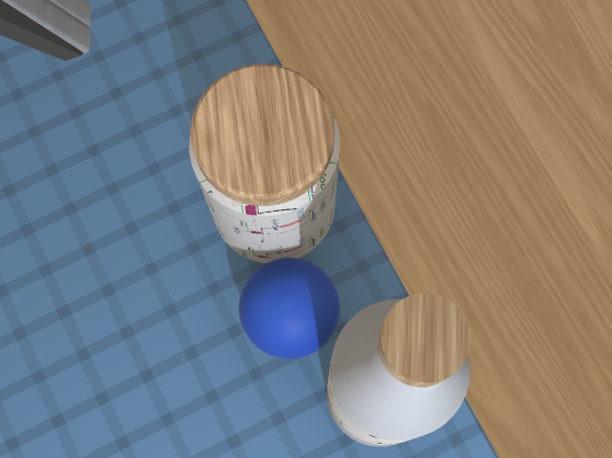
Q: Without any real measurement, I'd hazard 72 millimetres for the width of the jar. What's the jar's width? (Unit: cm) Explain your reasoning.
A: Depth ≈ 44.7 cm
Edge pixels: (194, 172), (339, 152)
Apparent span = sqrt((339 - 194)^2 + (172 - 152)^2) = 146 px
Focal length ≈ 920 px
Physical span = depth * apparent span / focal length = 44.7 * 146 / 920 = 7.1 cm
